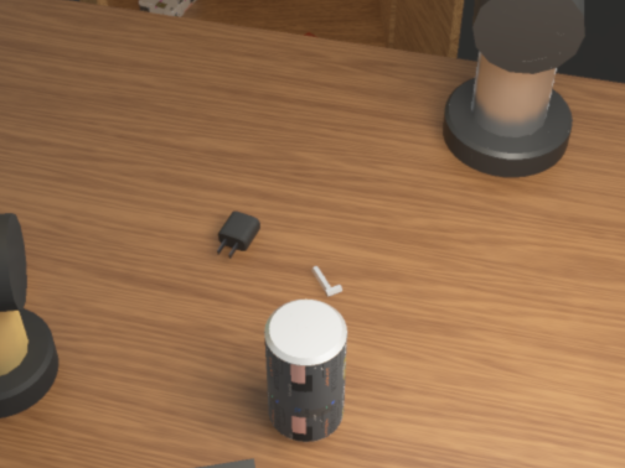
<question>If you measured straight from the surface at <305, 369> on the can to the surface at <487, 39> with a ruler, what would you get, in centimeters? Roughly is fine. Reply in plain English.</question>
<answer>Around 38 cm, point to point.</answer>
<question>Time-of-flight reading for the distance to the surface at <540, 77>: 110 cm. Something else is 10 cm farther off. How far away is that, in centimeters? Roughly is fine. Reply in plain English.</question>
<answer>That would be 120 cm.</answer>
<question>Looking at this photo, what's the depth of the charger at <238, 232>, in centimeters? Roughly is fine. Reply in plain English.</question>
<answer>It's 109 cm away.</answer>
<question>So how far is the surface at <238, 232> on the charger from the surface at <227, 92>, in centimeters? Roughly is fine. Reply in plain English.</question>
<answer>I get 23 cm.</answer>
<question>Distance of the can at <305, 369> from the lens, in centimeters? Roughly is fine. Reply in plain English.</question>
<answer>The camera is 87 cm from the can at <305, 369>.</answer>
